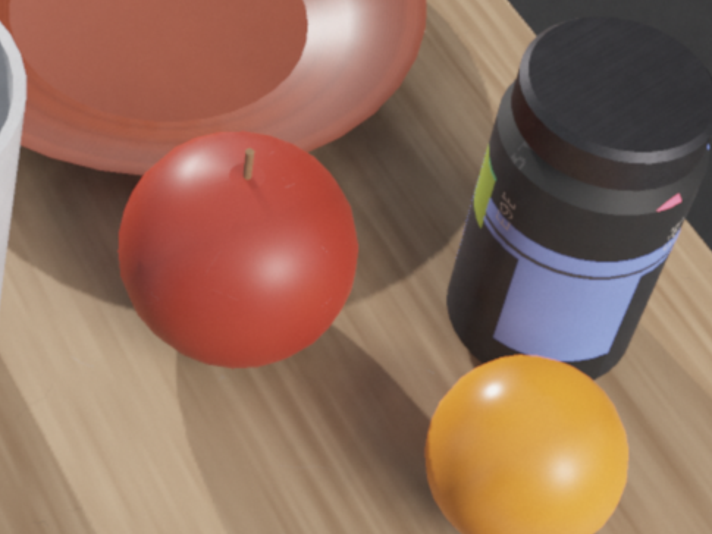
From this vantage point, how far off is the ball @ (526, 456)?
16.7in.
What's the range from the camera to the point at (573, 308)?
18.3in.
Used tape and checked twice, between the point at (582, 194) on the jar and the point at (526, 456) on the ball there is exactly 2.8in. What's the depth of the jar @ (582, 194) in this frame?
16.9in.
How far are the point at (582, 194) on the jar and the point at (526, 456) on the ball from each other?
2.8in.
